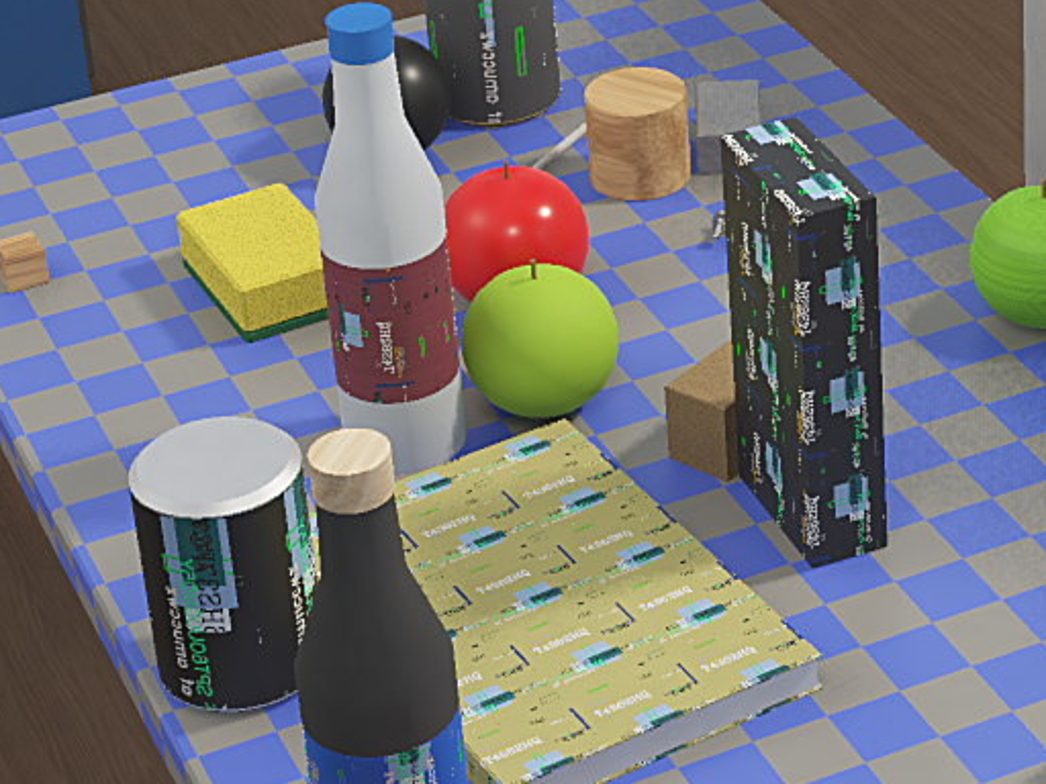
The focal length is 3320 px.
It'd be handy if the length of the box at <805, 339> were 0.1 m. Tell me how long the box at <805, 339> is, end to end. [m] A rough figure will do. 0.2 m
